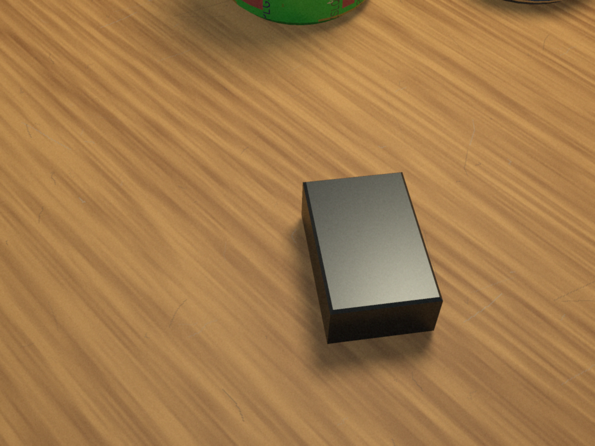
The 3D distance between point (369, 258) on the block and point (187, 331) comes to 7cm.
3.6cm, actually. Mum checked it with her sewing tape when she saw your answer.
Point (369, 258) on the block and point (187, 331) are 3.6cm apart.
